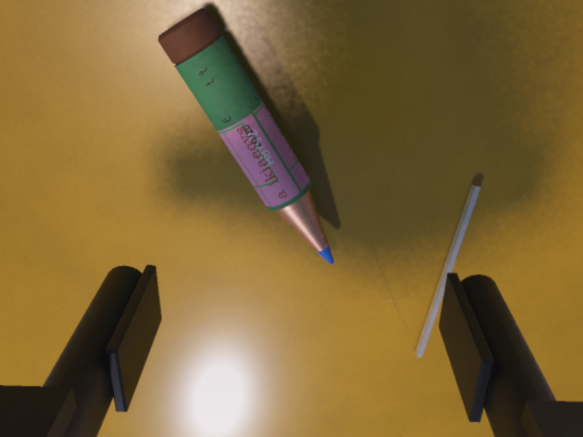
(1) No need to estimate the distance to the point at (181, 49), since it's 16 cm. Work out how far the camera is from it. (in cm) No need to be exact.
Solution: 16 cm.
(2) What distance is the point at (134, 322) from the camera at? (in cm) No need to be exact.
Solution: 12 cm.
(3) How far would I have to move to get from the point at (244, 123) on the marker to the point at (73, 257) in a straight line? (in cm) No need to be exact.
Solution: 9 cm.
